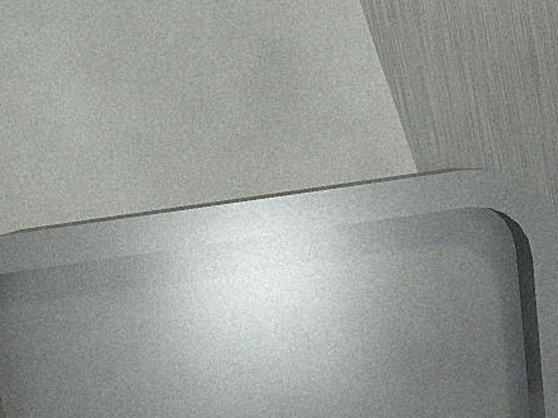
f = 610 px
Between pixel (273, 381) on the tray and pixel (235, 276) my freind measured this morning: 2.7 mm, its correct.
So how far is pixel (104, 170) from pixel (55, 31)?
About 3.1 cm apart.

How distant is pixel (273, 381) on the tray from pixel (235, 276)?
2.7 mm can't be right. It looks like about 2.7 cm.

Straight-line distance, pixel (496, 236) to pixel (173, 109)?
7.9 cm

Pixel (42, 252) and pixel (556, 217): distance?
Roughly 10.9 cm in a straight line.

